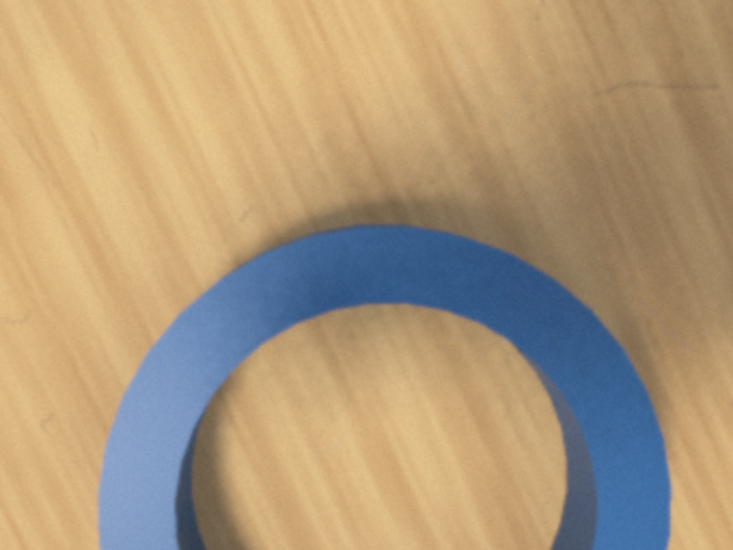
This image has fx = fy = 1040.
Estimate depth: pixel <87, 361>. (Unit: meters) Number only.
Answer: 0.206
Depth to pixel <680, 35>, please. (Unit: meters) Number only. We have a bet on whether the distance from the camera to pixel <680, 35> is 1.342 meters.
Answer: 0.206
